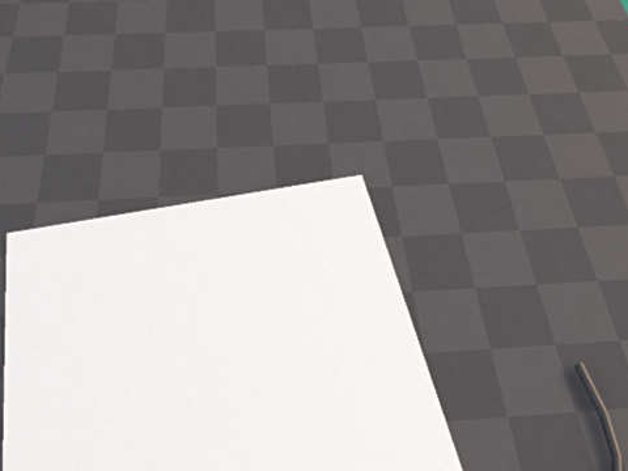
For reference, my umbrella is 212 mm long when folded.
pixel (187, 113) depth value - 423 mm.
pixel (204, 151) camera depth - 407 mm.
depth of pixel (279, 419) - 318 mm.
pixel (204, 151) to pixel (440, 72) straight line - 189 mm.
